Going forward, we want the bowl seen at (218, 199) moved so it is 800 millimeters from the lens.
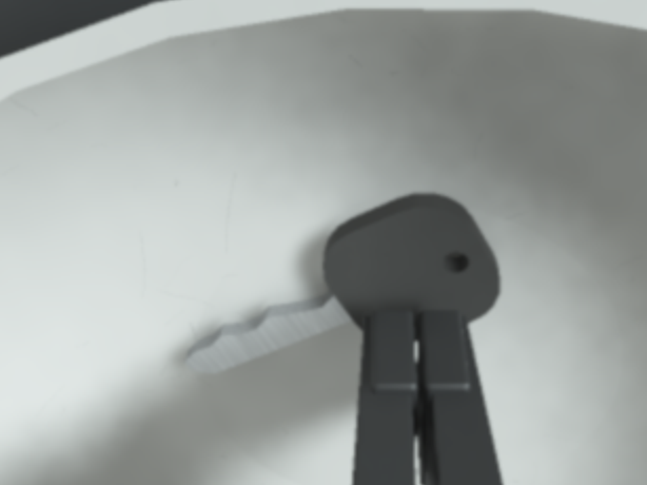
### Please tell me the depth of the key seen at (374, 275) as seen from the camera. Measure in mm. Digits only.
131

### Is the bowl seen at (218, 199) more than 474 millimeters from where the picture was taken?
no

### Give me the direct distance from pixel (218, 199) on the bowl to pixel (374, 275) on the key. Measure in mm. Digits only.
26

